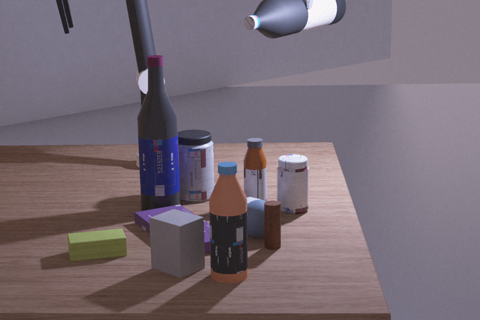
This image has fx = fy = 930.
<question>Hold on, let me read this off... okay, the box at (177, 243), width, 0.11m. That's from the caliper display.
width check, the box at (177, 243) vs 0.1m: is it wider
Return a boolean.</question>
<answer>true</answer>
